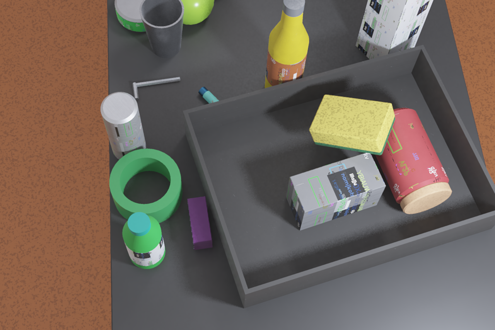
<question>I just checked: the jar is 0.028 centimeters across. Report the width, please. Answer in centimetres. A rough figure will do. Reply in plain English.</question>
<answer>I think there's been a mix-up: it looks like 8 centimeters, not 0.028 centimeters.</answer>
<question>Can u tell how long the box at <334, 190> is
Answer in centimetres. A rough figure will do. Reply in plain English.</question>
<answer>Probably 14 centimeters.</answer>
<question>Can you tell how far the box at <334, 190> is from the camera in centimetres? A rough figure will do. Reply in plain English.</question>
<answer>Roughly 110 centimeters.</answer>
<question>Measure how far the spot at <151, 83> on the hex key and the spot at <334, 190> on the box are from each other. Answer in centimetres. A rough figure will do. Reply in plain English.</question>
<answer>Around 37 centimeters, point to point.</answer>
